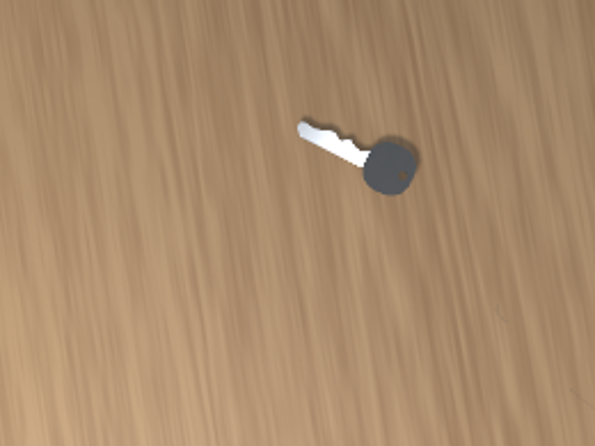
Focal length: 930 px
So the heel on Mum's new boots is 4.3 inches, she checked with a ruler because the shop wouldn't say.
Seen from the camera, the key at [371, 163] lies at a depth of 15.8 inches.
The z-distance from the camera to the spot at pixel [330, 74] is 16 inches.
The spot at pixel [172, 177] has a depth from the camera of 16.3 inches.
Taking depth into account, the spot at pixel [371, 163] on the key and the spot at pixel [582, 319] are 4.4 inches apart.
